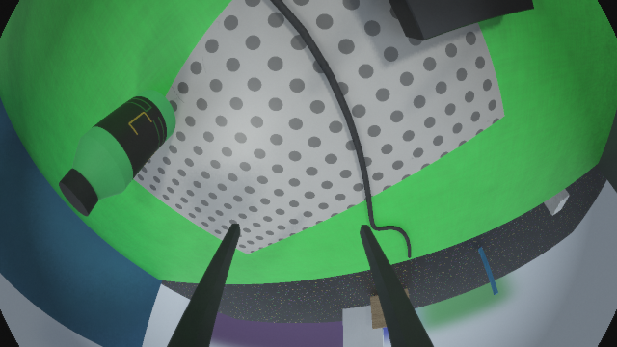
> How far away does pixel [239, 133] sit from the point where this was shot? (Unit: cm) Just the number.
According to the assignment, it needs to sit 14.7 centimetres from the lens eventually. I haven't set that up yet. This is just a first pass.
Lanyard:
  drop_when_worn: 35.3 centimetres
16.3
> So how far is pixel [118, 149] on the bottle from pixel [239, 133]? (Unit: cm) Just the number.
9.6
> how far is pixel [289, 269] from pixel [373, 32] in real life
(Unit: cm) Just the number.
34.3
